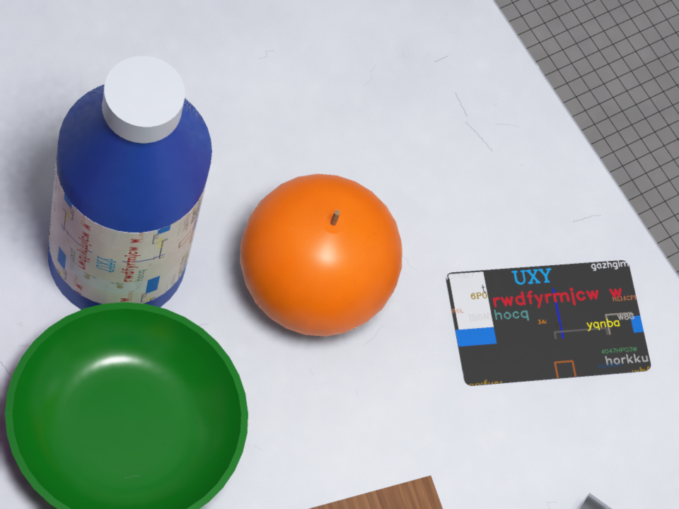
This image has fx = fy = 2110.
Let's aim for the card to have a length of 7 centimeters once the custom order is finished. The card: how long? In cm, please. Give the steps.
Depth ≈ 93.6 cm
Edge pixels: (455, 329), (639, 314)
Span in pixels = √((639 - 455)² + (329 - 314)²) = 185 px
True span = depth × span in pixels / focal length = 93.6 × 185 / 2110 = 8.2 cm
